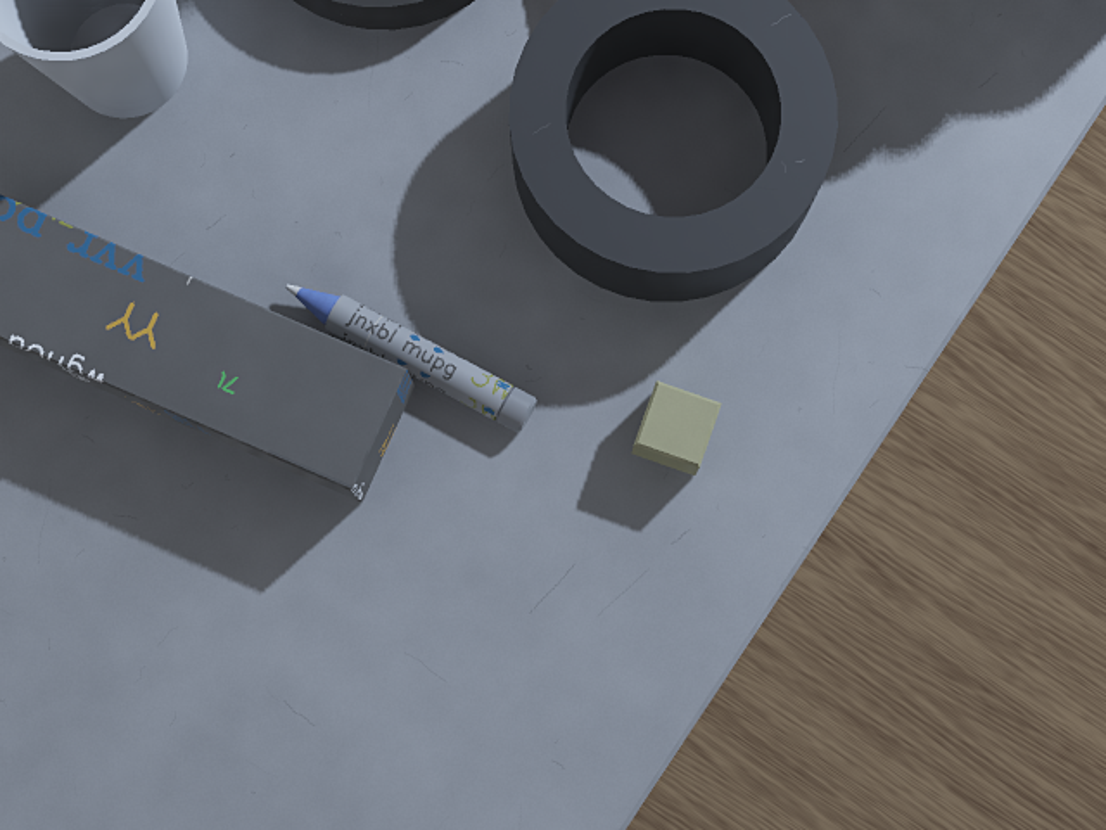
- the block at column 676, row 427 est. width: 2.4 centimeters.
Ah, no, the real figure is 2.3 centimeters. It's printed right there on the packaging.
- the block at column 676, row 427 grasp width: 2.3 centimeters.
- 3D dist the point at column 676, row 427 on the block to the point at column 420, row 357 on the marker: 9.3 centimeters.
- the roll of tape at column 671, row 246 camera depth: 64 centimeters.
